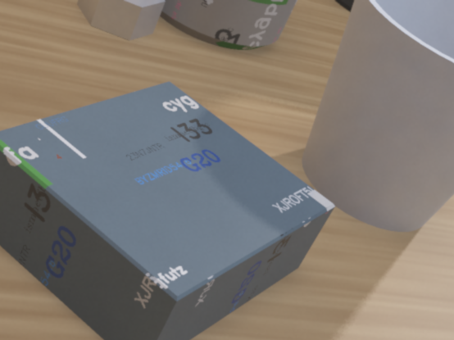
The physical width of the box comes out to 85 millimeters.
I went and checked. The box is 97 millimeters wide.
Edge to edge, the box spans 97 millimeters.
